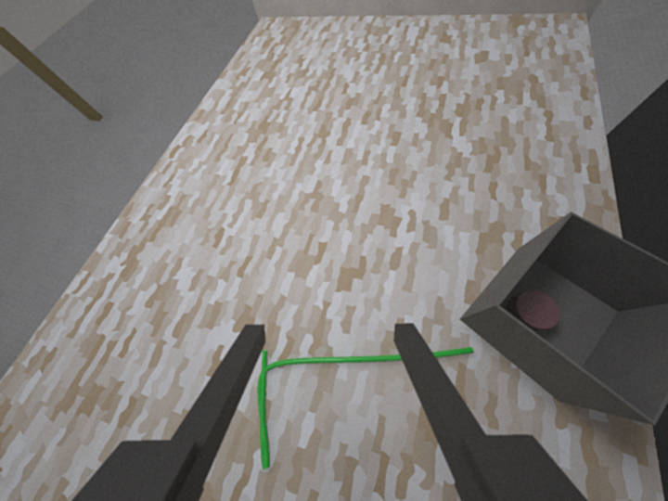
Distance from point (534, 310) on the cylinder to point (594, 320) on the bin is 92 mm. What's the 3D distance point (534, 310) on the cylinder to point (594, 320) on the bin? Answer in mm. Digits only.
92
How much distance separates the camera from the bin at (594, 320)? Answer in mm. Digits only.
327
